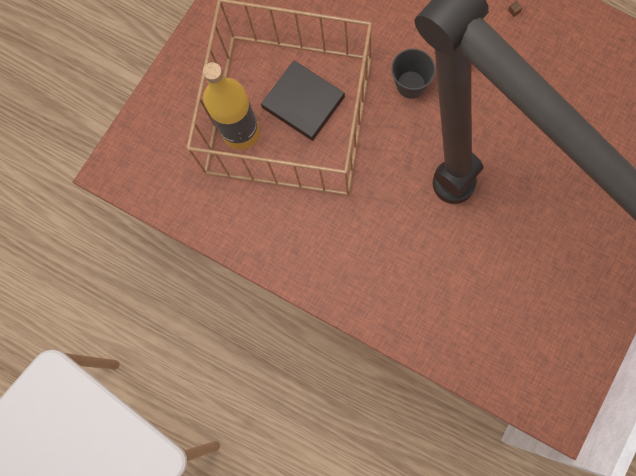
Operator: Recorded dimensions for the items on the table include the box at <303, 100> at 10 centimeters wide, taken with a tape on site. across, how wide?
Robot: 10 centimeters wide.
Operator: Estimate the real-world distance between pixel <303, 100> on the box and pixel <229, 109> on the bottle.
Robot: It comes to 17 centimeters.
